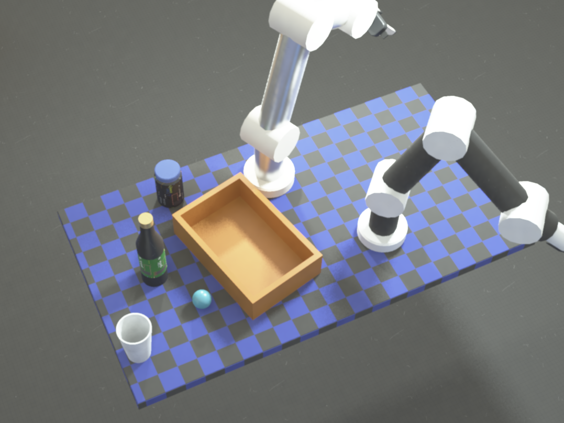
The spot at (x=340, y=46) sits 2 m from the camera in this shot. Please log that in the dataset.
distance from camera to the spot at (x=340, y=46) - 2 m
